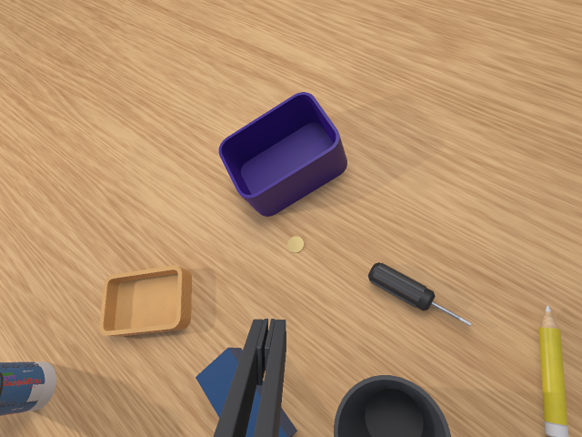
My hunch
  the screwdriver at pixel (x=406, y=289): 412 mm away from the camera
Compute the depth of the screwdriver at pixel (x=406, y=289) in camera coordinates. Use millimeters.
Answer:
331
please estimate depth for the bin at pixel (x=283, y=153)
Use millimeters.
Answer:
434
